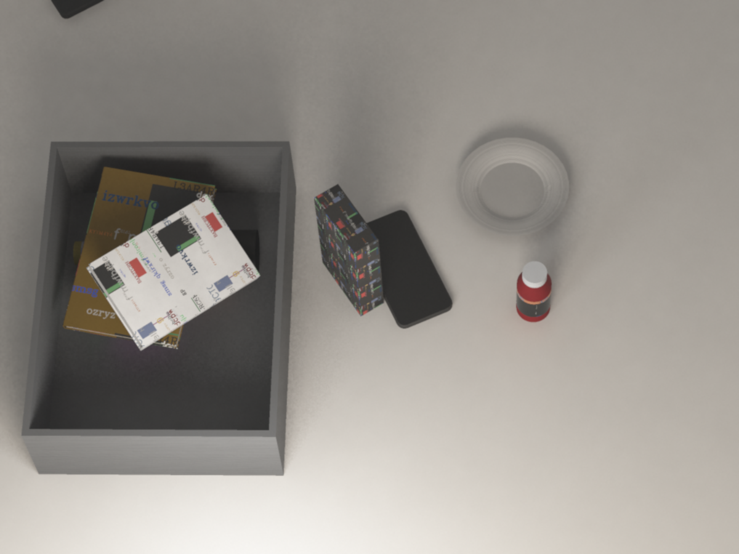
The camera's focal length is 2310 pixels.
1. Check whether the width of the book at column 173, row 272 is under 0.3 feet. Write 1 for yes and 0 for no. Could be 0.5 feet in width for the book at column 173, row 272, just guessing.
0
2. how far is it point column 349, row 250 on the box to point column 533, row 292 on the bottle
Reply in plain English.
approx 0.8 feet
